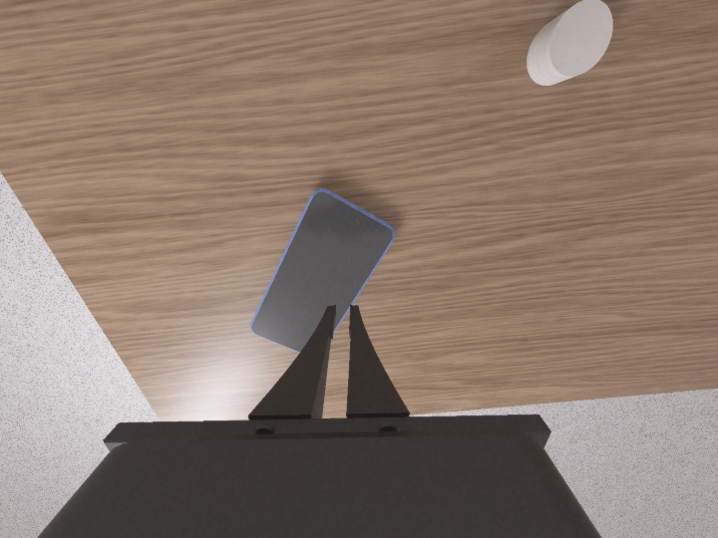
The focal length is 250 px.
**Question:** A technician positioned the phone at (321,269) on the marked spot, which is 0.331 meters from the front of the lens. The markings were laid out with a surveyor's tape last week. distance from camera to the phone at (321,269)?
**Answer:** 0.331 meters.

